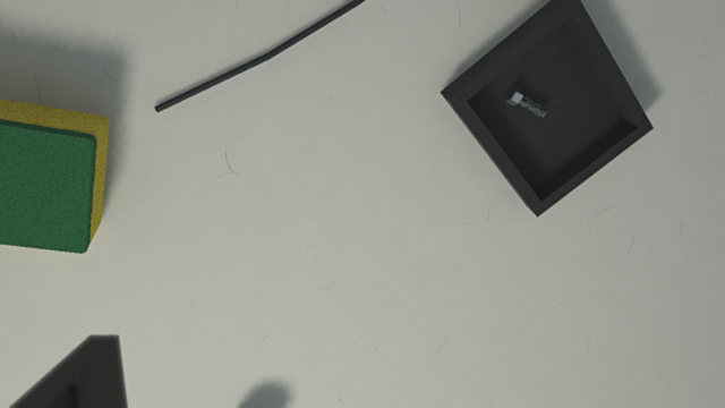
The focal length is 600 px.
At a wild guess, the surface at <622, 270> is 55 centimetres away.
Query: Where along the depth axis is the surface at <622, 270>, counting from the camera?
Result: 45 centimetres
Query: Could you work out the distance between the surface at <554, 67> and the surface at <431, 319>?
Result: 19 centimetres
